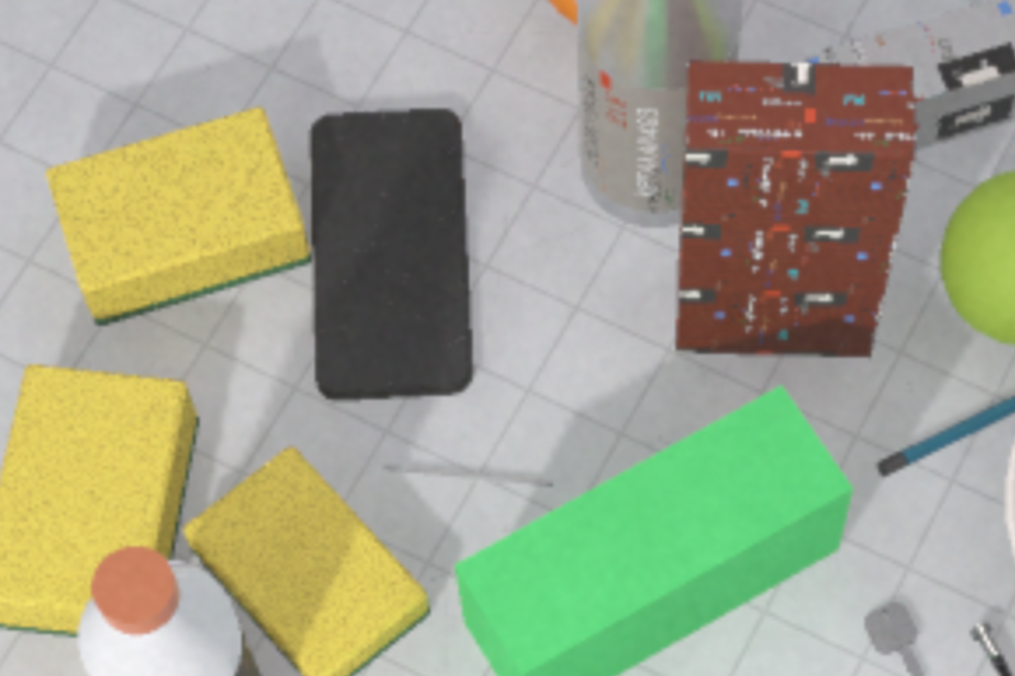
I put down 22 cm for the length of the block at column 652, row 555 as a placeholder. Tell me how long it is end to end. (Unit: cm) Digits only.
16.4
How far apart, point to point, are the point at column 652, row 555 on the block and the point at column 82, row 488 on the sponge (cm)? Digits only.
24.8
